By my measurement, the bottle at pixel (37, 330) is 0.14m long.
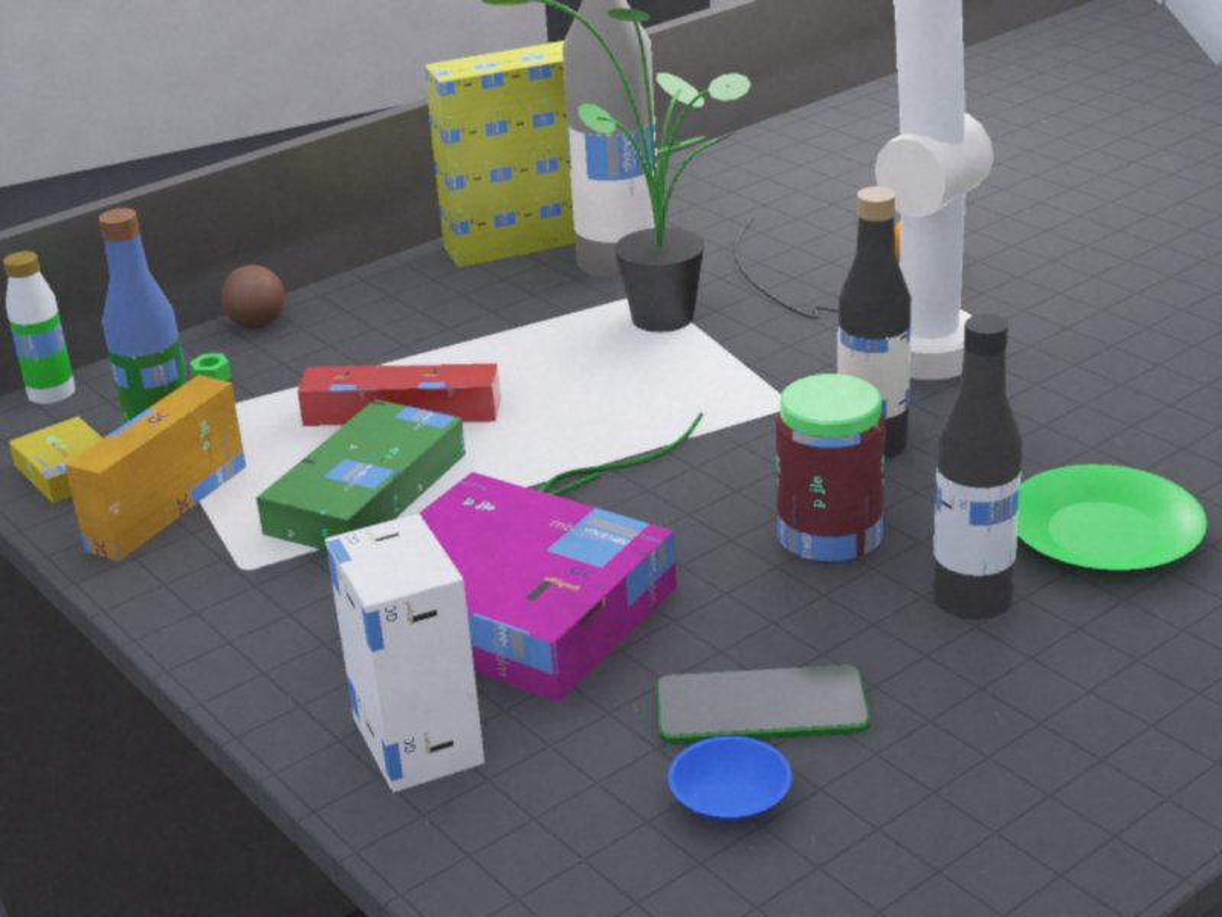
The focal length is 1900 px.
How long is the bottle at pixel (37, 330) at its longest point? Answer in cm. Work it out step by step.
Real size ≈ 14.0 cm (your figure)
No estimate is needed, so the answer is 14.0 cm.
